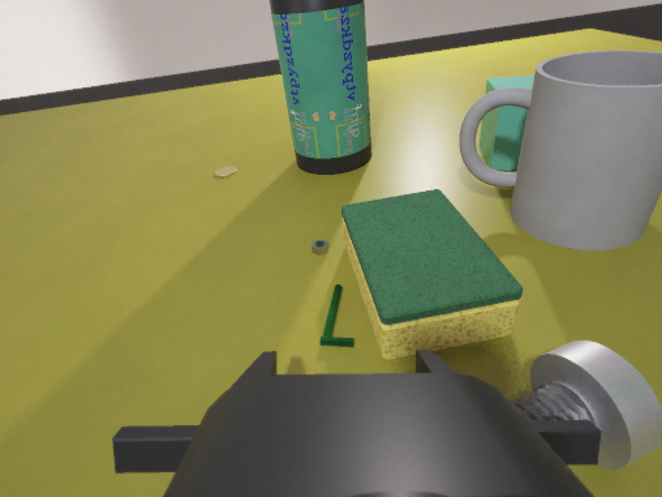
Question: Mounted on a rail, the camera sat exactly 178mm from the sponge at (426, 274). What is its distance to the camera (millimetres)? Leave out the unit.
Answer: 178

